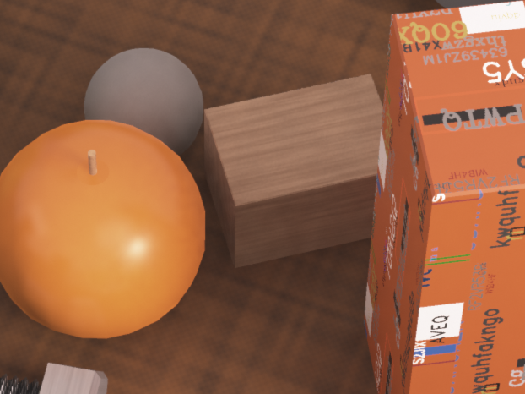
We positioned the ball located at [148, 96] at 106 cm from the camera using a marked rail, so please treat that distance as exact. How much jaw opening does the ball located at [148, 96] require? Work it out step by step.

Distance from the camera: about 106.0 cm (your figure)
Edge pixels: (94, 74), (202, 115)
Size in the image = sqrt((202 - 94)^2 + (115 - 74)^2) = 116 px
Focal length: about 2680 px
True size = distance from the camera * size in the image / focal length = 106.0 * 116 / 2680 = 4.6 cm
